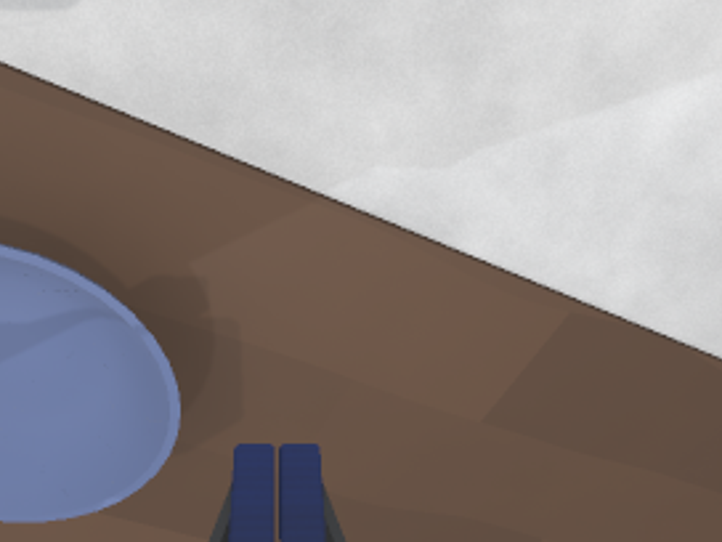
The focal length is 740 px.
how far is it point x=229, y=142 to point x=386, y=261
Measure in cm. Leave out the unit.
5.7
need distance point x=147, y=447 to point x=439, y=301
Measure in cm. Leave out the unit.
10.1
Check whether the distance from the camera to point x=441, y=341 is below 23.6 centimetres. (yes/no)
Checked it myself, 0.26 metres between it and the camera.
no
